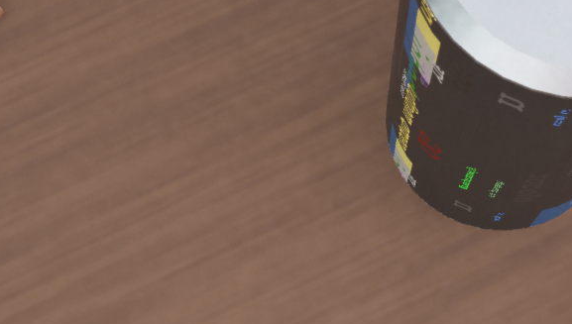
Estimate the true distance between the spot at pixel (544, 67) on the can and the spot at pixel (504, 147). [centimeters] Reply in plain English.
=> They're about 4 centimetres apart.
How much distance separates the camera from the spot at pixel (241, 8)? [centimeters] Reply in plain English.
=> Its depth is about 33 centimetres.
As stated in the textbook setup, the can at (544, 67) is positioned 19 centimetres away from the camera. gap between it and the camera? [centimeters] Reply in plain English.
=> I'll go with the given 19 centimetres.
